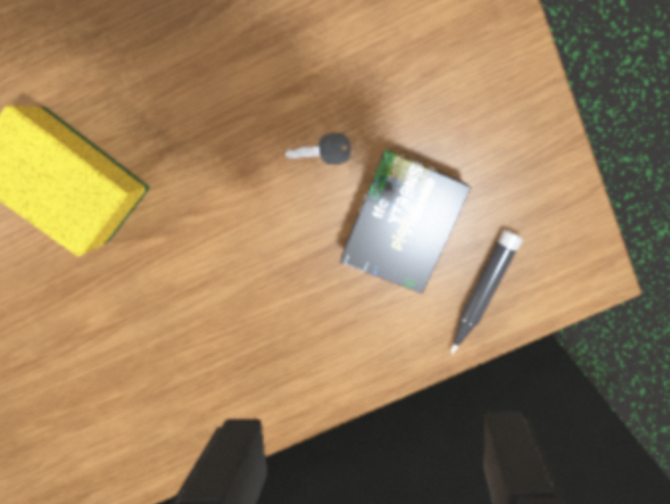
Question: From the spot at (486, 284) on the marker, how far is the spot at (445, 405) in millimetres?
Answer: ~685 mm

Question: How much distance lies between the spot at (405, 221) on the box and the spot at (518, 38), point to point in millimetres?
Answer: ~163 mm

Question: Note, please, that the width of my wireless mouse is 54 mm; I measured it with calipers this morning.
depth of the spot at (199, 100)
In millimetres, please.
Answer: ~368 mm

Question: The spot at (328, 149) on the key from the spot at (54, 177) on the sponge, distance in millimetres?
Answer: ~190 mm

